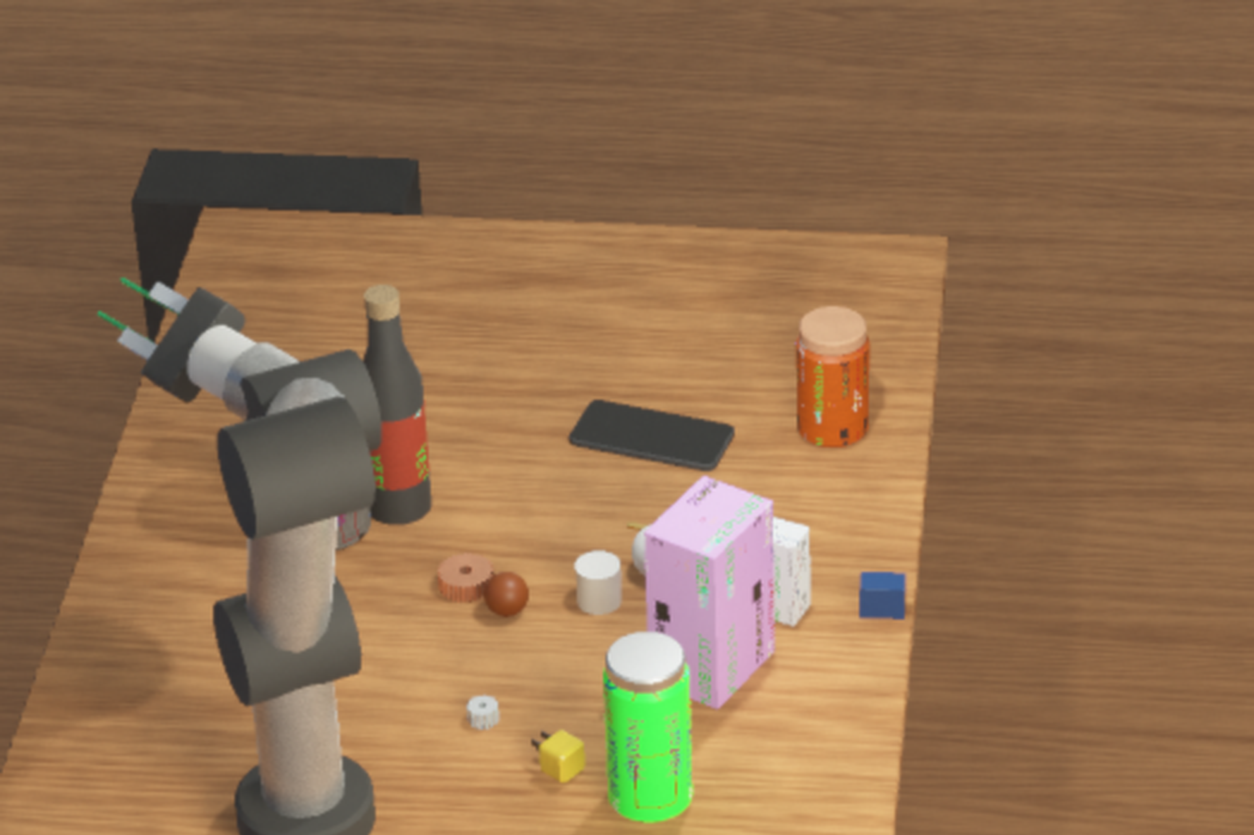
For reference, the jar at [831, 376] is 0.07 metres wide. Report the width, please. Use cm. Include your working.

Real size ~ 7.0 cm (given)
Answer: 7.0 cm
